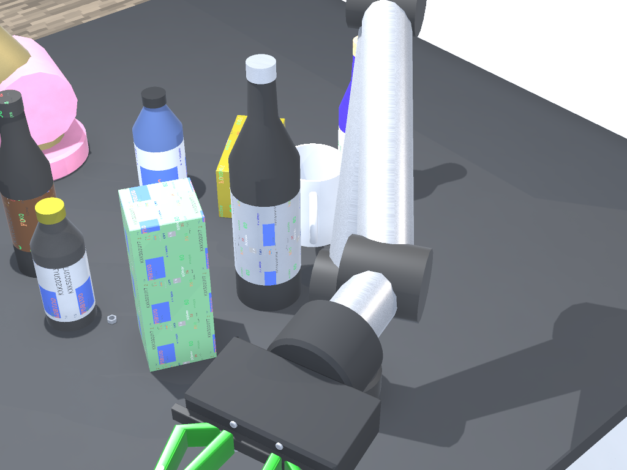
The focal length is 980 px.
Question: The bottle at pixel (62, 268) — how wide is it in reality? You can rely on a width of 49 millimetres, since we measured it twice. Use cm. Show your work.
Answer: True span = 4.9 cm, as given
No estimate is needed, so the answer is 4.9 cm.
